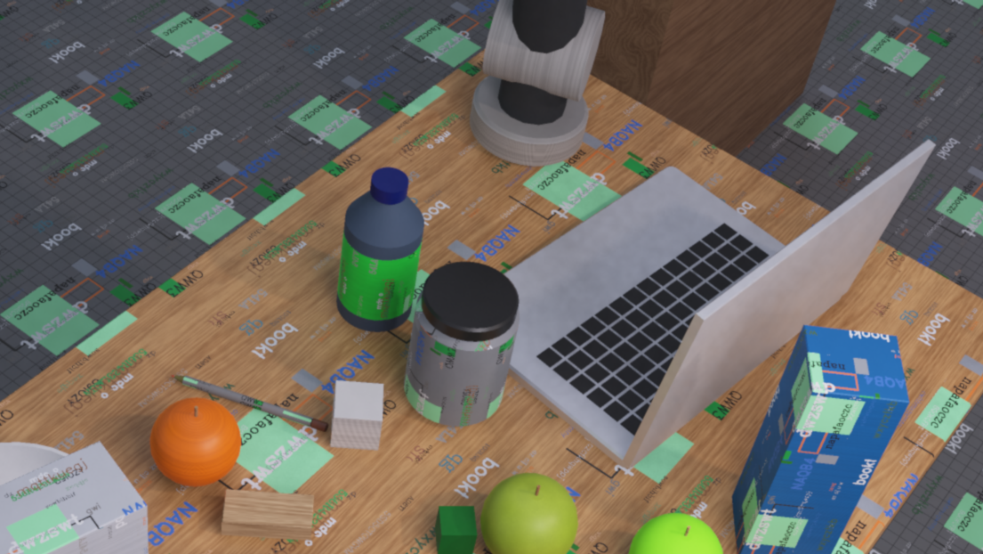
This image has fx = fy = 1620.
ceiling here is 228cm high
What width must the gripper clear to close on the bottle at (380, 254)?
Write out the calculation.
Distance from the camera ~ 131.8 cm
Edges: (343, 244), (419, 255)
Apparent size = sqrt((419 - 343)**2 + (255 - 244)**2) = 77 px
Physical size = distance from the camera * apparent size / focal length = 131.8 * 77 / 1620 = 6.3 cm
